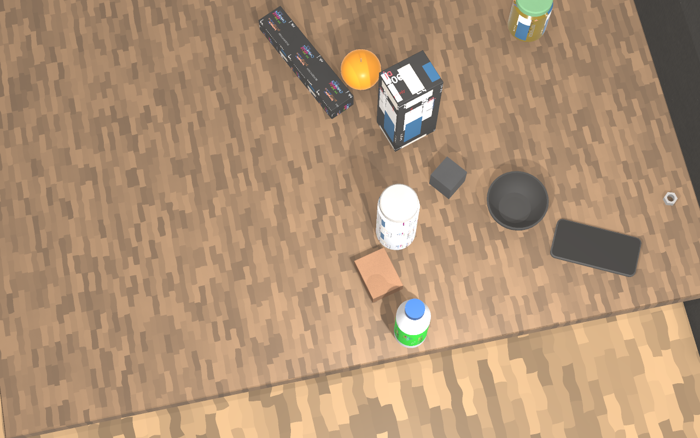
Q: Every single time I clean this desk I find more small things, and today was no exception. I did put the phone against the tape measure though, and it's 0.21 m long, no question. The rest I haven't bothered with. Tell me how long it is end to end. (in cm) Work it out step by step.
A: Real size ≈ 21.0 cm (given)
No estimate is needed, so the answer is 21.0 cm.
